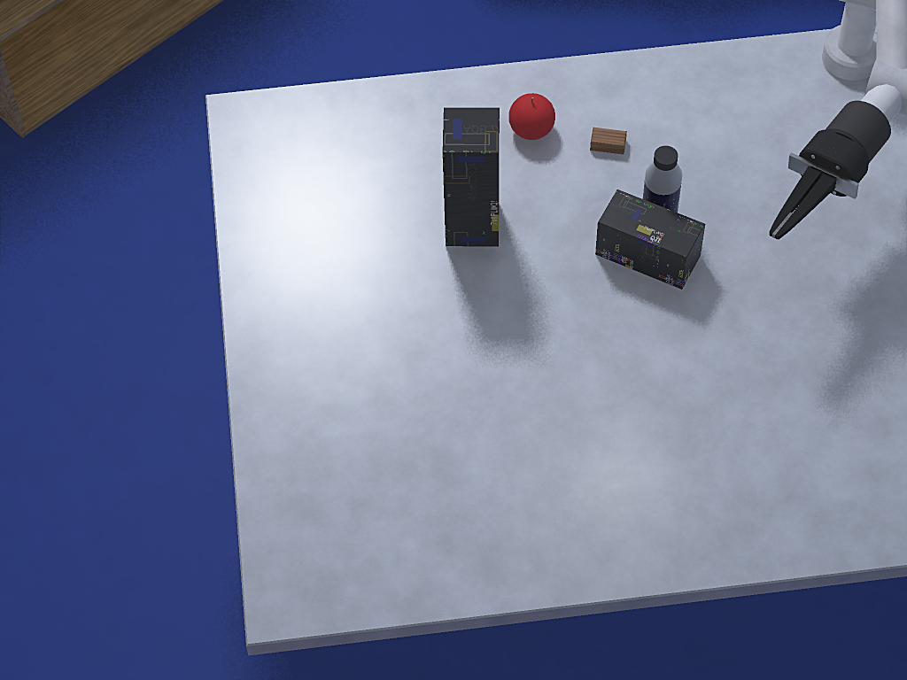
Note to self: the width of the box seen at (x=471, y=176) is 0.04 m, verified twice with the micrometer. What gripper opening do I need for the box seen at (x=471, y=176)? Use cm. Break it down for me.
Physical size ≈ 4.0 cm (your figure)
No estimate is needed, so the answer is 4.0 cm.
